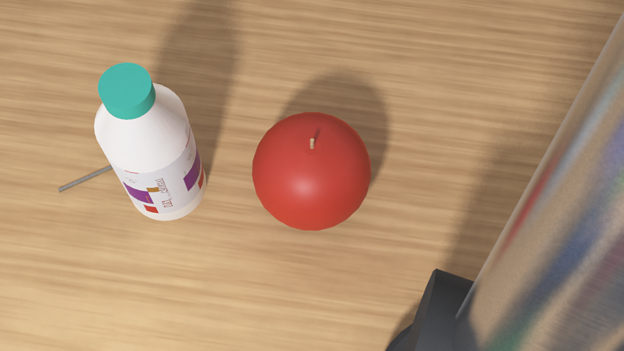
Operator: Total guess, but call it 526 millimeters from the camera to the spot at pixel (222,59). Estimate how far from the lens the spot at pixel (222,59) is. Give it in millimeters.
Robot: 591
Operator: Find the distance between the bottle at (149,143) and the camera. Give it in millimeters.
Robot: 438
